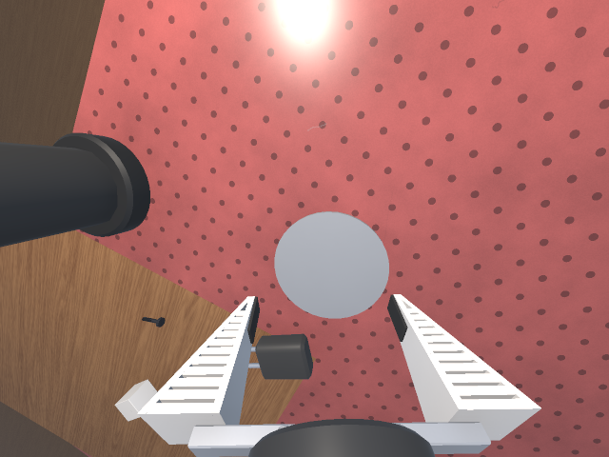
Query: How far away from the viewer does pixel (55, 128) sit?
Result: 126.1 centimeters
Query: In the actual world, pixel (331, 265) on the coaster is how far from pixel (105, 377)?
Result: 33.5 centimeters
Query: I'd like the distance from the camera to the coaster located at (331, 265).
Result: 18.4 centimeters
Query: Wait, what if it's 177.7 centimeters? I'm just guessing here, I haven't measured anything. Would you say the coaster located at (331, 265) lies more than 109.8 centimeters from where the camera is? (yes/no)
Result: no
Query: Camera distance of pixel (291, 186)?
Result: 17.8 centimeters
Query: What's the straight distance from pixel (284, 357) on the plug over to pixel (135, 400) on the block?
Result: 19.6 centimeters
